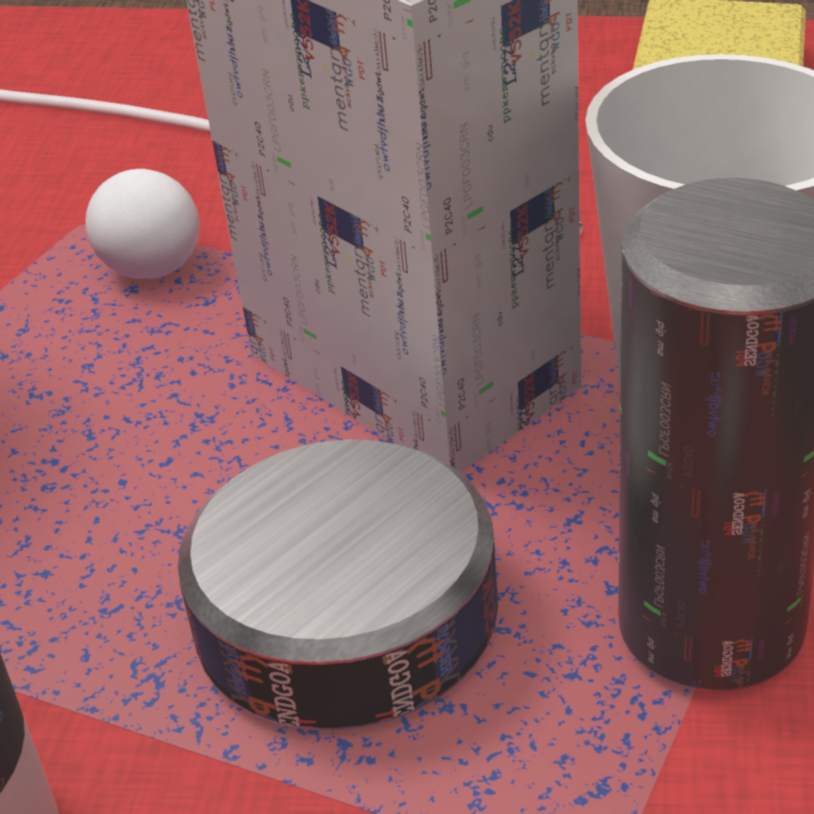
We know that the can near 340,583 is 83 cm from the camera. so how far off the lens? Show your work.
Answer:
Depth ~ 83.0 cm (from the question)
There's nothing to calculate: the depth is 83.0 cm.
